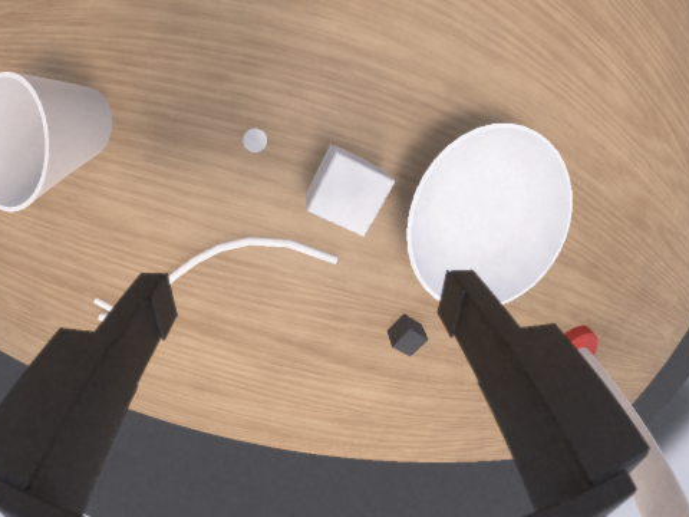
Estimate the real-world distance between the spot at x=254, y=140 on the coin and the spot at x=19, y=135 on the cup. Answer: ~191 mm
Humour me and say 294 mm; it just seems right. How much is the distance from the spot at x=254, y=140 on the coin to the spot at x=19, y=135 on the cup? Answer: ~191 mm
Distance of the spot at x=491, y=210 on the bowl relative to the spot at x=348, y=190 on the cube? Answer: ~140 mm
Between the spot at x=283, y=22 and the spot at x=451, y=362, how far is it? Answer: ~365 mm
